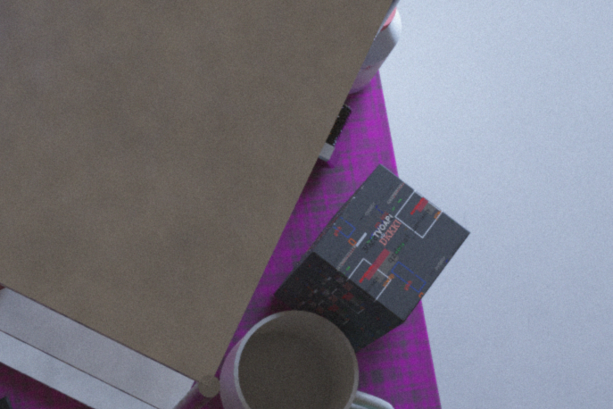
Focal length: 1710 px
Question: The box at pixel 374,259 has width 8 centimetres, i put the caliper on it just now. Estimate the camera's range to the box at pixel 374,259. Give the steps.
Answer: Physical size ≈ 8.0 cm (as stated)
Edges: (325, 227), (420, 300)
Size in pixels = √((420 - 325)² + (300 - 227)²) = 120 px
Depth = focal length × physical size / size in pixels = 1710 × 8.0 / 120 = 114.0 cm
